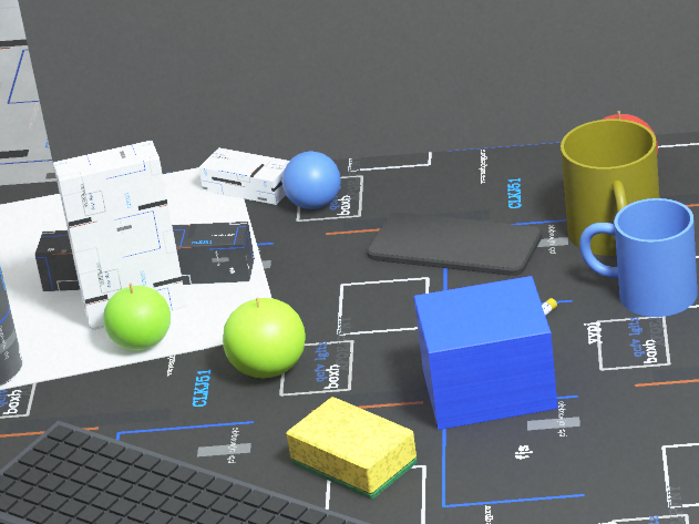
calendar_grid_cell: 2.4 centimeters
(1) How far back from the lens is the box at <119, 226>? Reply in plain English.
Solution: The camera is 232 centimeters from the box at <119, 226>.
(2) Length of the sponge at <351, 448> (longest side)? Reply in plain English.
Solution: Around 10 centimeters long.
